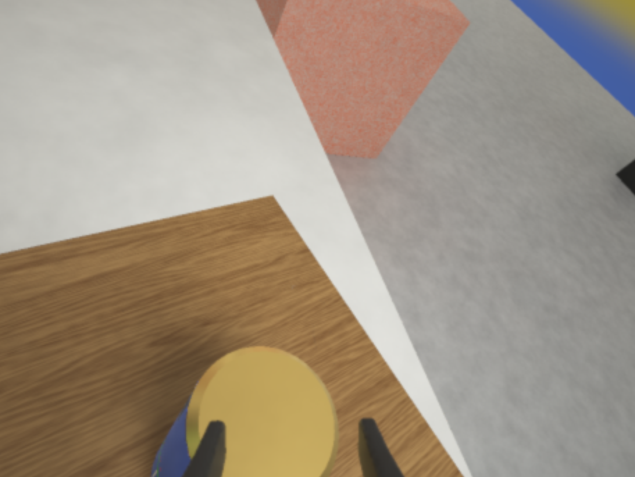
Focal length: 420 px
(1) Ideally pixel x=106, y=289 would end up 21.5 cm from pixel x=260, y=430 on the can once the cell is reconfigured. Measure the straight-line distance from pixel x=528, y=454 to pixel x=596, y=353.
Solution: 60.9 cm
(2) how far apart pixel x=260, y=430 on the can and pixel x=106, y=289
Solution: 19 cm
